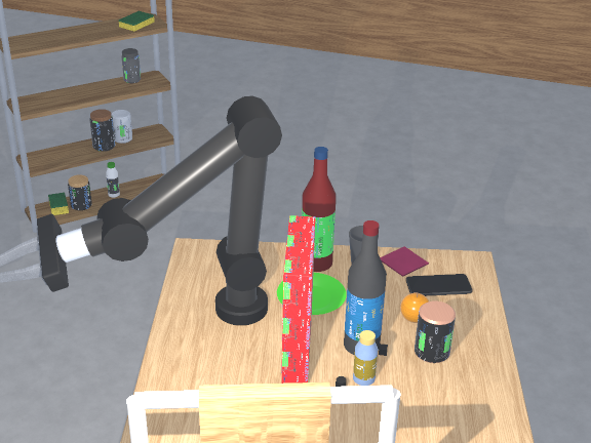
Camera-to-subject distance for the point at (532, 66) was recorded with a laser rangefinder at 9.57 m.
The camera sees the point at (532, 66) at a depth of 9.57 m.
